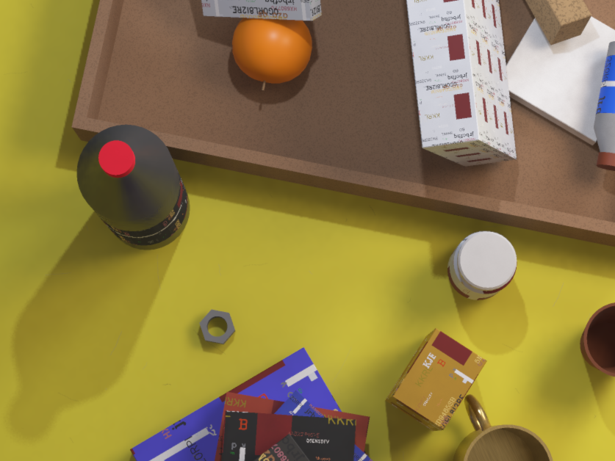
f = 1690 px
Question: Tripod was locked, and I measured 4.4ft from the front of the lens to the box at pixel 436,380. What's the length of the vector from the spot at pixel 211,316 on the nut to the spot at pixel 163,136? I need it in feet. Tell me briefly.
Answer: Straight line: 0.5ft.

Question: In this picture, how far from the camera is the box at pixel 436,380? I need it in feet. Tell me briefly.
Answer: It's 4.4ft, as stated.

